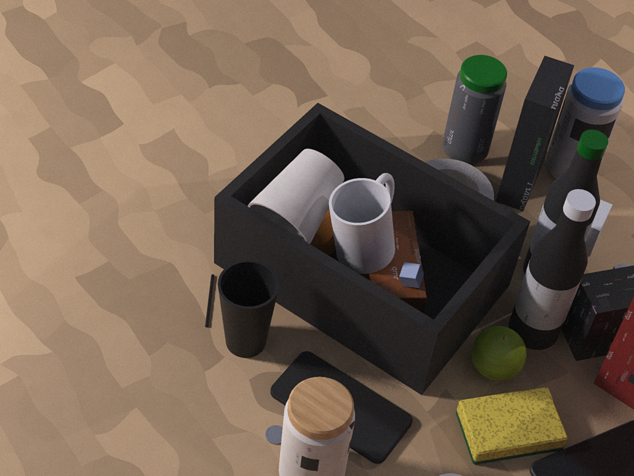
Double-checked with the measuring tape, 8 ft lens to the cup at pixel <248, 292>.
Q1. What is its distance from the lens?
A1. 8 ft

